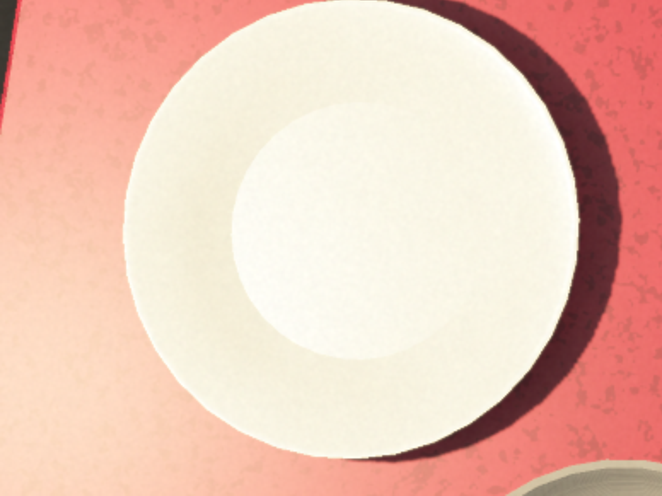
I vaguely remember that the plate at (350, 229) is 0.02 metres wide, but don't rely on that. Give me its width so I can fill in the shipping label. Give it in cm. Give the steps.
Distance from the camera ≈ 210.0 cm
Edges: (148, 330), (555, 126)
Size in the image = √((555 − 148)² + (330 − 126)²) = 455 px
Focal length ≈ 5660 px
Real size = distance from the camera × size in the image ÷ focal length = 210.0 × 455 ÷ 5660 = 16.9 cm
